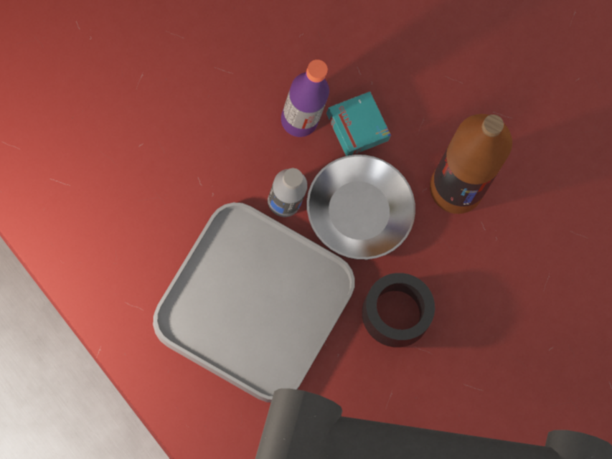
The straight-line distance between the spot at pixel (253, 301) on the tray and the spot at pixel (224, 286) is 0.05 metres.
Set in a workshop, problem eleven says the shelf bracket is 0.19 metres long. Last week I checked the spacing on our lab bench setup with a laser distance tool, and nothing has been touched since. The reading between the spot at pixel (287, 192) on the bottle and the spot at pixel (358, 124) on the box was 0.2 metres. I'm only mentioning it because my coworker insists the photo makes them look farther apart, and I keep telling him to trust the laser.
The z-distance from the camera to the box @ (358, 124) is 4.07 metres.
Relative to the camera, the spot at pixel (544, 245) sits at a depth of 4.08 metres.
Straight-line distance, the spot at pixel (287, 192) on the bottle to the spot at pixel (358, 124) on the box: 0.2 metres.
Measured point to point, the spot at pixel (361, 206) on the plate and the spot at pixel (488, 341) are 0.3 metres apart.
